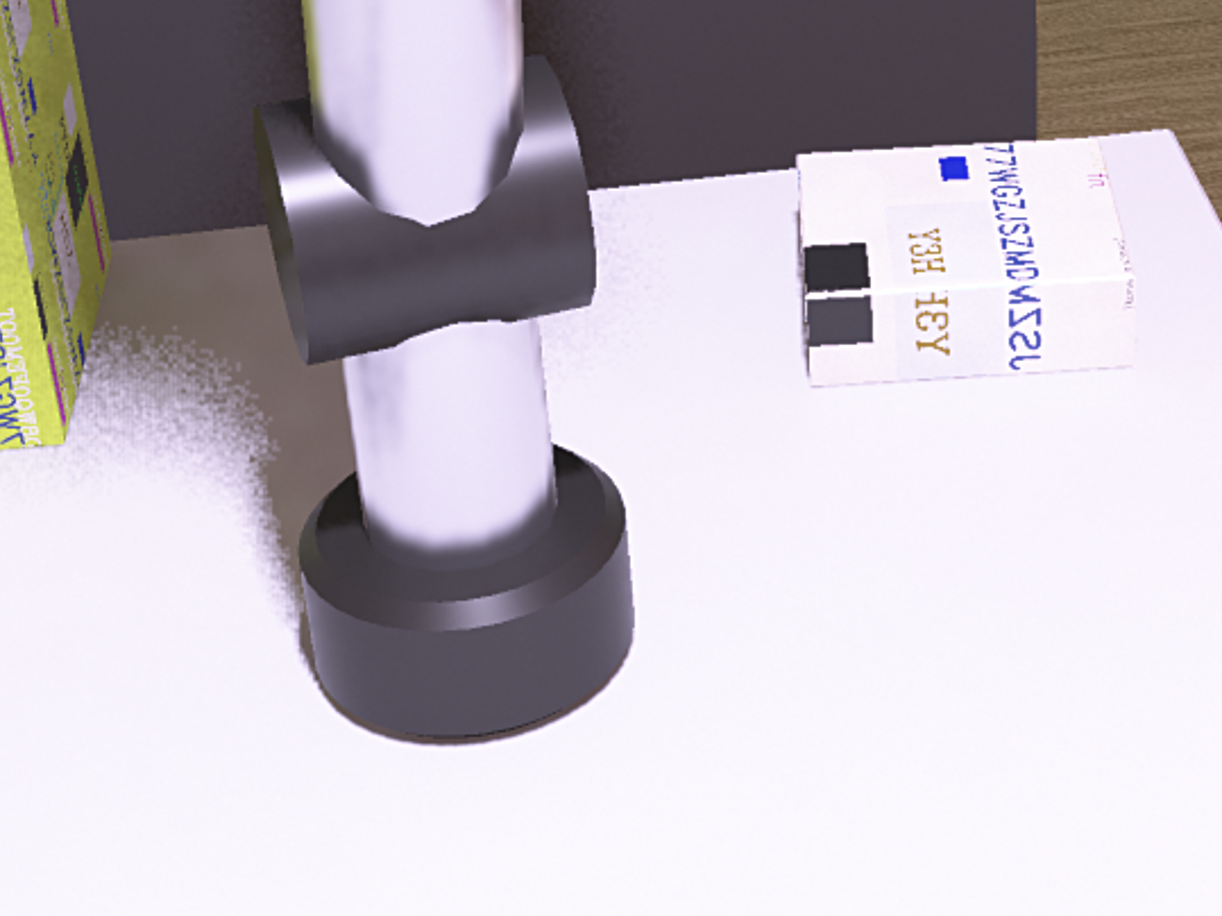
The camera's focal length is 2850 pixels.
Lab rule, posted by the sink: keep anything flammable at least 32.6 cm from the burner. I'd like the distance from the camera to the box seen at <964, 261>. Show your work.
Actual size ≈ 8.1 cm
Edges: (803, 270), (1128, 250)
Size in pixels = √((1128 - 803)² + (270 - 250)²) = 326 px
Distance = focal length × actual size / size in pixels = 2850 × 8.1 / 326 = 70.8 cm
